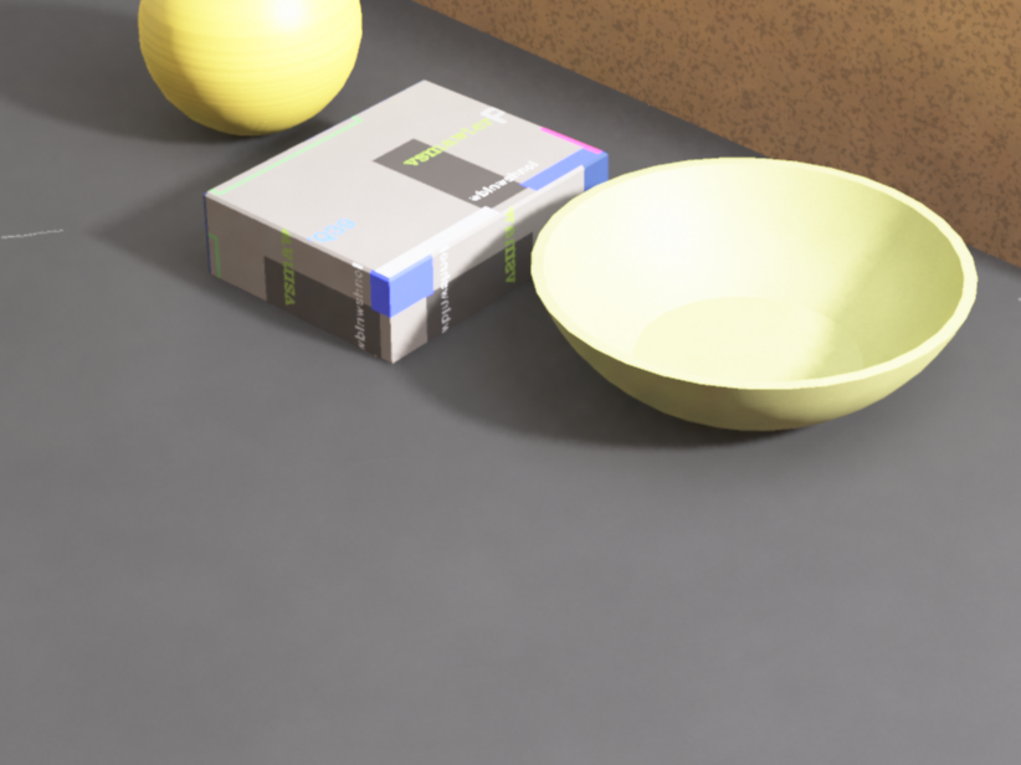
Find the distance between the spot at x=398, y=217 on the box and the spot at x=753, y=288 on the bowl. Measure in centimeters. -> ~9.7 cm
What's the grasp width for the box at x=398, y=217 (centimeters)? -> ~9.8 cm
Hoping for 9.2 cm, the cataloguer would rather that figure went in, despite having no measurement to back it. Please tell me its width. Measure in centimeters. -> ~9.8 cm
